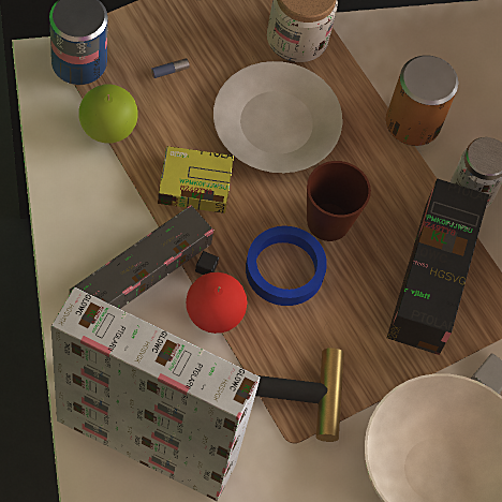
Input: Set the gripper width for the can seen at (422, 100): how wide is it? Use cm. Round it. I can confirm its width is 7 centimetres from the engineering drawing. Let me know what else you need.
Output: 7
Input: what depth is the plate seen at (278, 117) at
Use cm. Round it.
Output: 190
